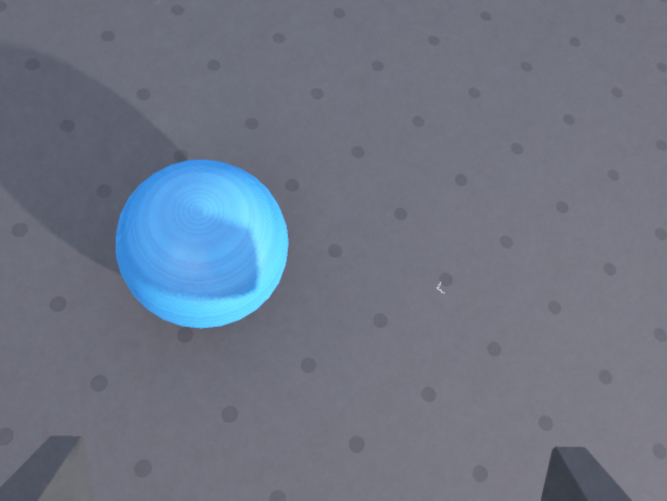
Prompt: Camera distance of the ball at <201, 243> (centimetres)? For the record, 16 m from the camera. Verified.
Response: About 16.2 cm, going by the photo. Is 16 m a typo?

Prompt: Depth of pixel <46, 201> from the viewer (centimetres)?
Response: 21.3 cm.

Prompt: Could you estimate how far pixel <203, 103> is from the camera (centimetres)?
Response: 23.7 cm.

